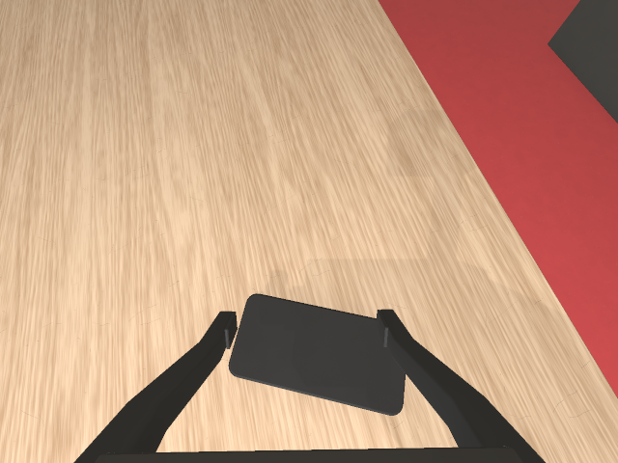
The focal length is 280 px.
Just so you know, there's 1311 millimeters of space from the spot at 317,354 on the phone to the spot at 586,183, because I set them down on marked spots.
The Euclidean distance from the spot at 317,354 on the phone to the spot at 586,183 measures 1311 millimeters.
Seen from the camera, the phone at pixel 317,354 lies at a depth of 188 millimeters.
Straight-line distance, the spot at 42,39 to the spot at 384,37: 398 millimeters.
